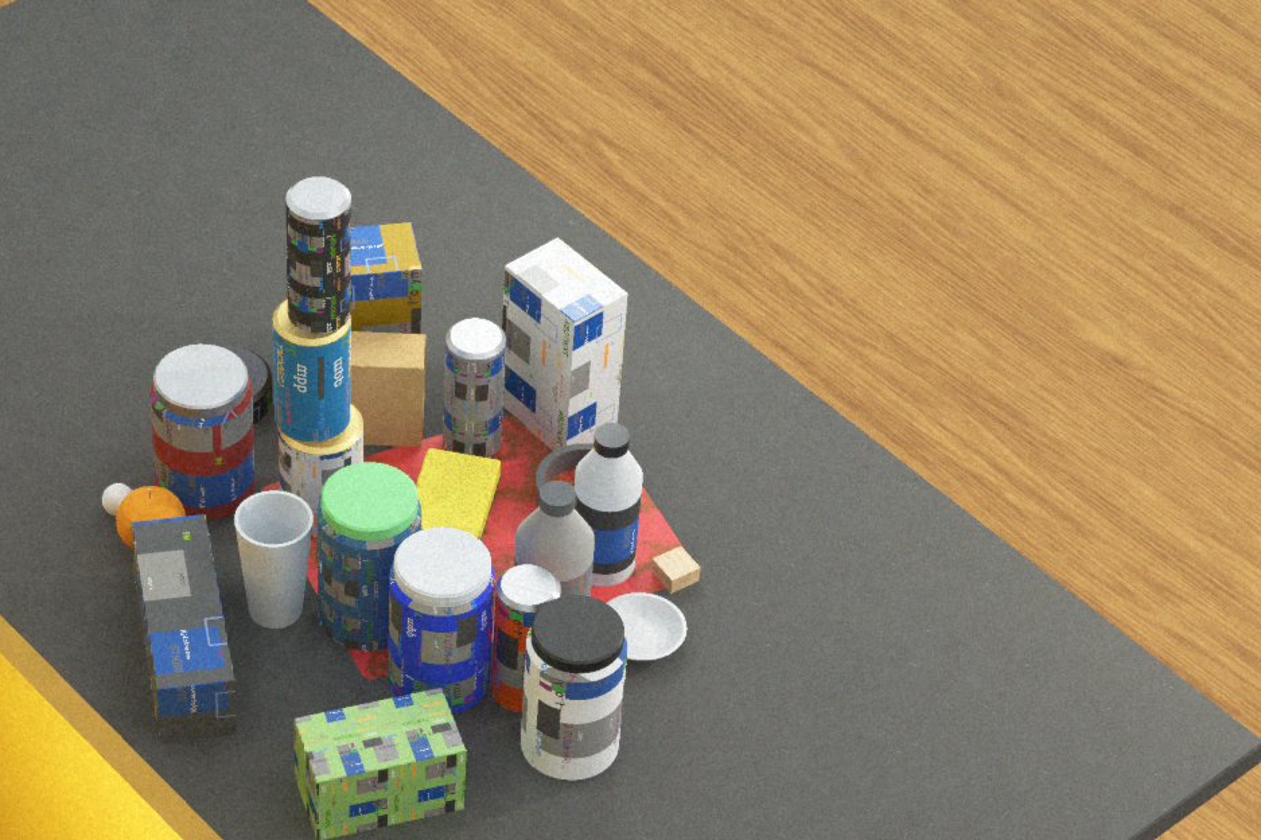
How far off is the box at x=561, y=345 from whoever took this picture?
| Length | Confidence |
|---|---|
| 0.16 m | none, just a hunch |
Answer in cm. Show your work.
Physical size: about 18.7 cm
Edge pixels: (558, 449), (567, 246)
Apparent size = sqrt((567 - 558)^2 + (449 - 246)^2) = 203 px
Focal length: about 3400 px
Distance from the camera = focal length * physical size / apparent size = 3400 * 18.7 / 203 = 313.2 cm
